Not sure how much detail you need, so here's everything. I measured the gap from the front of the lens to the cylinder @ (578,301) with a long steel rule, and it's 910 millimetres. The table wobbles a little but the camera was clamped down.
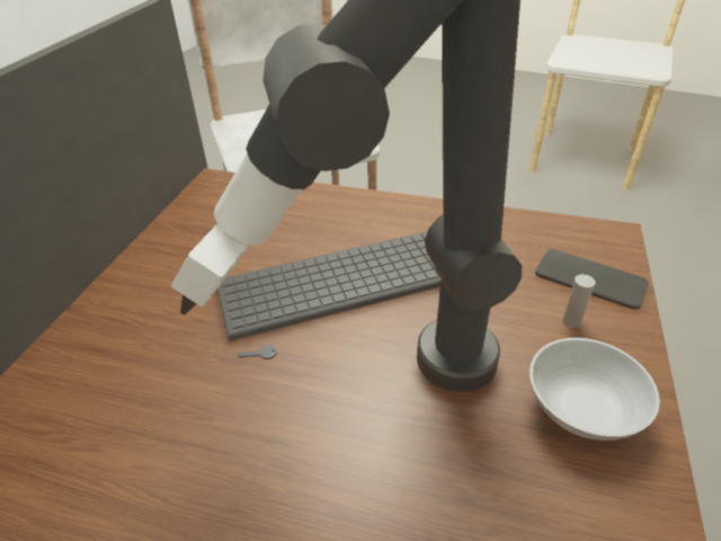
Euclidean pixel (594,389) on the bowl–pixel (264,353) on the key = 529 millimetres
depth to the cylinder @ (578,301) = 910 millimetres
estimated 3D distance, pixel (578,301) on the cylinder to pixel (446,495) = 399 millimetres
